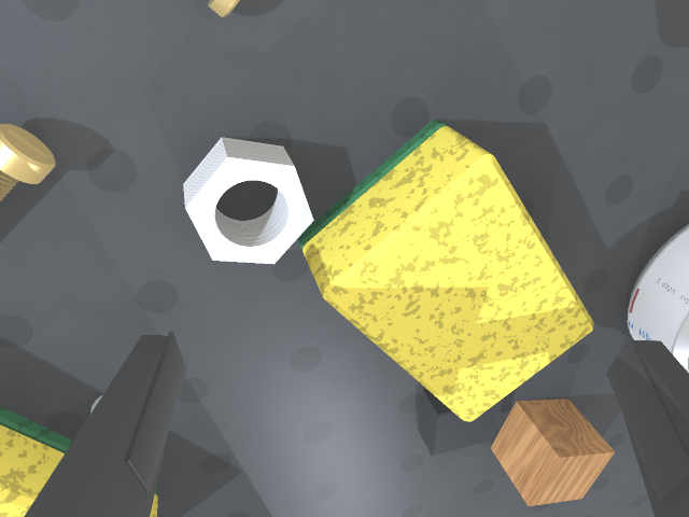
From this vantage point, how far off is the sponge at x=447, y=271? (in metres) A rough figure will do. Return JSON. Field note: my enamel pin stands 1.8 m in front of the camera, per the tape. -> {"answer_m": 0.15}
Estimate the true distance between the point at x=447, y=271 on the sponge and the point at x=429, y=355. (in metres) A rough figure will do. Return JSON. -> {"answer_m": 0.03}
